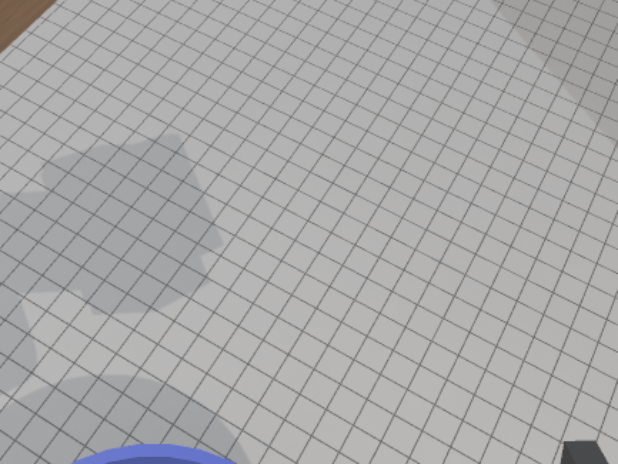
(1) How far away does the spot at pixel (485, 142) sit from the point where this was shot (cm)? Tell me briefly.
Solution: Estimated at 27.3 centimetres.
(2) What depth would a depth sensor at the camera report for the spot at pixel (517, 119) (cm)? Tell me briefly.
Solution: Around 27.9 centimetres.
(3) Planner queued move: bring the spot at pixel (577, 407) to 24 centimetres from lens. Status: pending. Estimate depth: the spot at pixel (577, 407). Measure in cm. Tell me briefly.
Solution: That's 22.7 centimetres.
